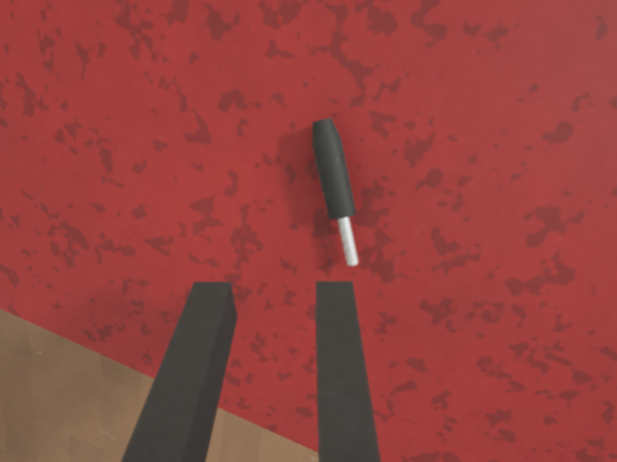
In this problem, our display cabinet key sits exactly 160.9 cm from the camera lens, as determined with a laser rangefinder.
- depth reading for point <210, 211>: 12.6 cm
